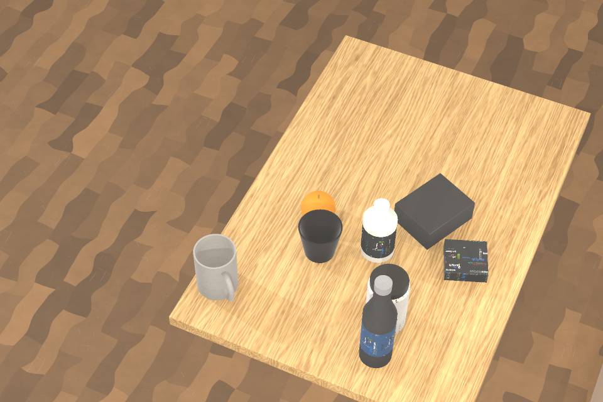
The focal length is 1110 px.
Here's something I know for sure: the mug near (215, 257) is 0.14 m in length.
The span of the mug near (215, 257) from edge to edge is 0.08 m.
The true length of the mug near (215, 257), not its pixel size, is 0.14 m.
